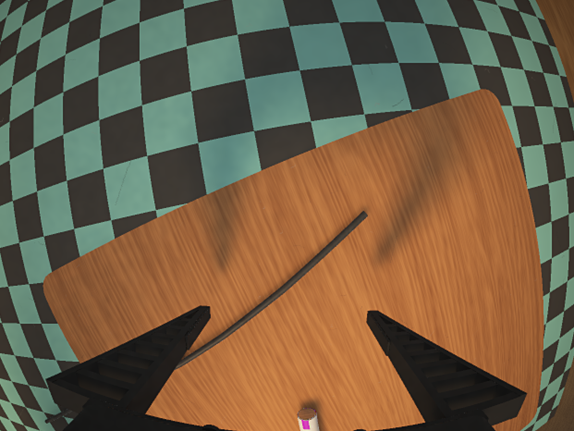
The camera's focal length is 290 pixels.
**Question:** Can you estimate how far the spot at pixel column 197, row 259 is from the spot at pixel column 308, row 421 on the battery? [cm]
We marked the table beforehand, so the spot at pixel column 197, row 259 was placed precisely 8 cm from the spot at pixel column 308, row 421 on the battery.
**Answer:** 8 cm

